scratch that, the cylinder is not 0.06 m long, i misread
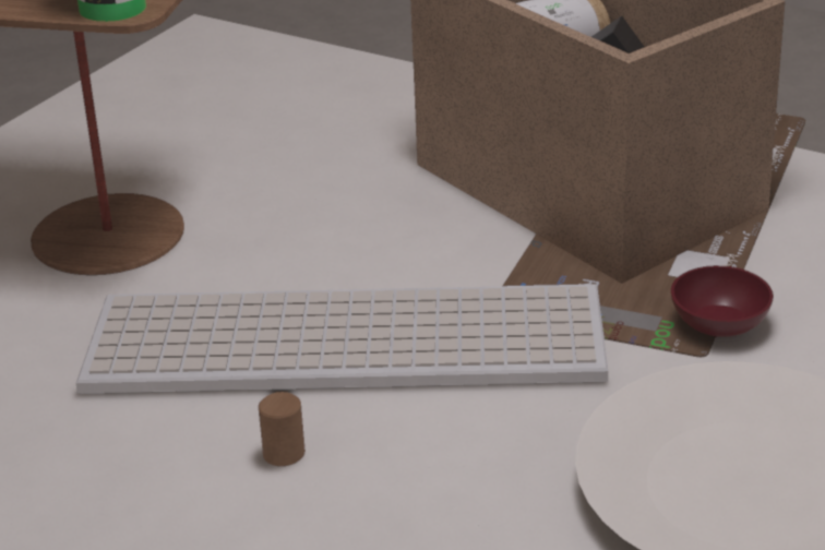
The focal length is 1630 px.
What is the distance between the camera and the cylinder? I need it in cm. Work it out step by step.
Actual size ≈ 5.6 cm
Endpoints: (278, 392), (285, 465)
Apparent size = √((285 − 278)² + (465 − 392)²) = 73 px
Depth = focal length × actual size ÷ apparent size = 1630 × 5.6 ÷ 73 = 125.0 cm
